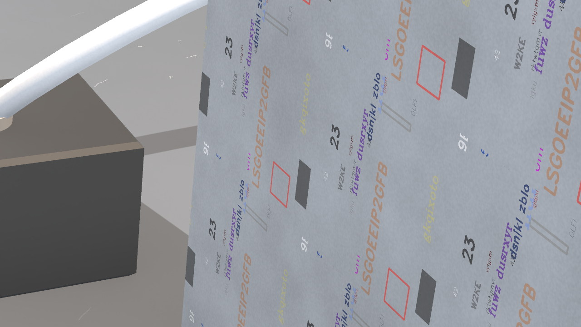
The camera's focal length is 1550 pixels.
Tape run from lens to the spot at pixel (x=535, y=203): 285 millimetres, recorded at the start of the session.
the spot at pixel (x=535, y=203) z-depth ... 285 millimetres
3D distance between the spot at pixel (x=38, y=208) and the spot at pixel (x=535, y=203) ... 198 millimetres
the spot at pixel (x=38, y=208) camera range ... 444 millimetres
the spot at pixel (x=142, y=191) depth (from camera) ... 520 millimetres
